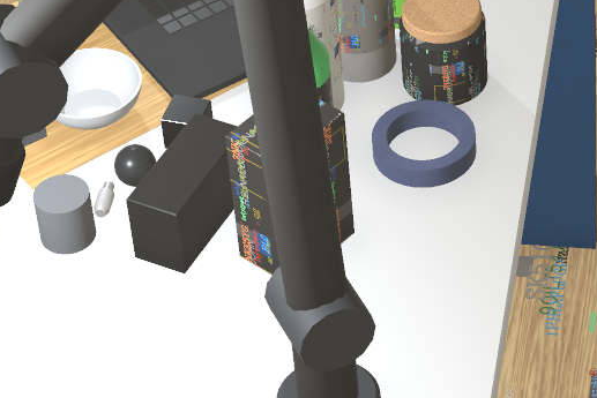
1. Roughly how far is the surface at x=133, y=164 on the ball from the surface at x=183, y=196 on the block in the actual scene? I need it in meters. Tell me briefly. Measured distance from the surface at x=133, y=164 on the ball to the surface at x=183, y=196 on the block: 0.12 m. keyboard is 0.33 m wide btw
0.12 m, as you mentioned.
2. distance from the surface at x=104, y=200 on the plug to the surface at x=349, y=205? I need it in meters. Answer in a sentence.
I get 0.25 m.
